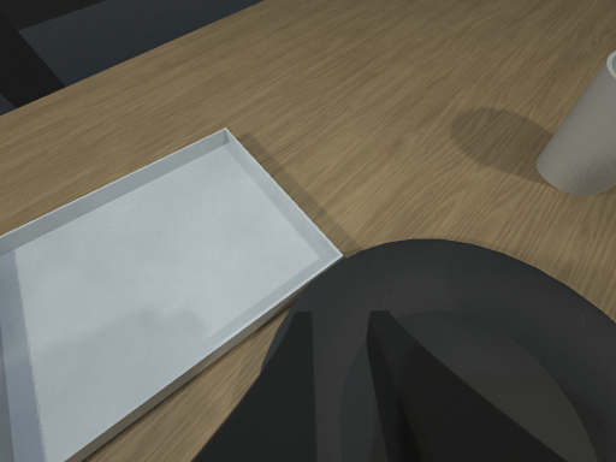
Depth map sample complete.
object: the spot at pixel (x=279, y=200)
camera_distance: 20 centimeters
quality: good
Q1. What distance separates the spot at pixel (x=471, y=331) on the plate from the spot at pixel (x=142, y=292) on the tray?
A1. 20.2 centimeters

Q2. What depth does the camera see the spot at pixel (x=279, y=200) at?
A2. 20 centimeters

